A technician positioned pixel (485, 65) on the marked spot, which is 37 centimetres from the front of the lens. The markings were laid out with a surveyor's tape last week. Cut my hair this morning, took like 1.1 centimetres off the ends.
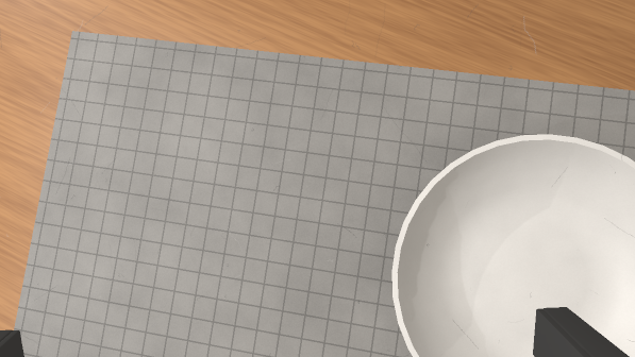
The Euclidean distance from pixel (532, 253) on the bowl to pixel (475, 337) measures 7.5 centimetres.
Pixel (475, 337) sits 34.6 centimetres from the camera.
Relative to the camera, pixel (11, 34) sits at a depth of 43.2 centimetres.
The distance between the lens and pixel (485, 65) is 37 centimetres.
